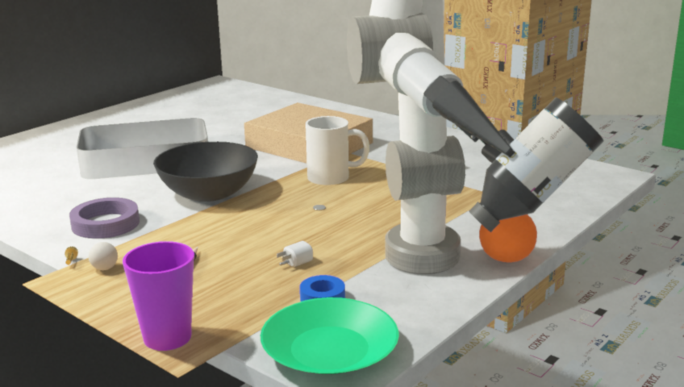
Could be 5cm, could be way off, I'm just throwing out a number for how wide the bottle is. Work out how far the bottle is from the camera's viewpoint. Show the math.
Physical span ≈ 5.1 cm
Edge pixels: (514, 153), (553, 191)
Span in the image = √((553 - 514)² + (191 - 153)²) = 54 px
Focal length ≈ 850 px
Depth = focal length × physical span / span in the image = 850 × 5.1 / 54 = 80.3 cm
